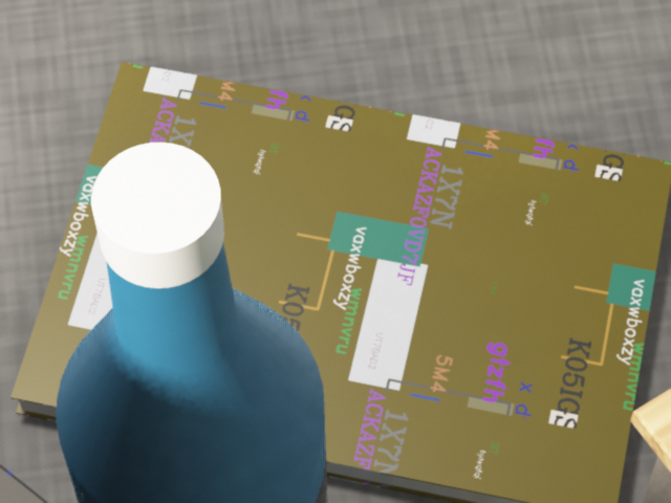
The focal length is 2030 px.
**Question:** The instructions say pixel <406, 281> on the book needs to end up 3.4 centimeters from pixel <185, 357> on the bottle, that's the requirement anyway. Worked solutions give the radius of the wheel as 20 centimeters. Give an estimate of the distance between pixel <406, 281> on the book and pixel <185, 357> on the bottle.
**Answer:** 28.2 centimeters

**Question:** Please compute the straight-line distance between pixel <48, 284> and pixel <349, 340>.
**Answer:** 11.9 centimeters

